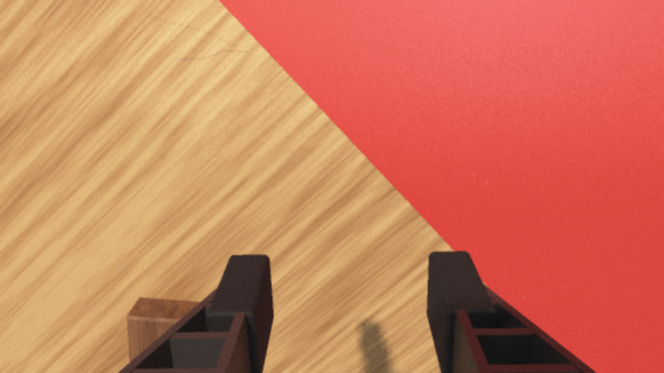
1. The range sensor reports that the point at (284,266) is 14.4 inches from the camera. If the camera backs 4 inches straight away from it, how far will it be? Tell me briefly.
That would be 18.4 inches.
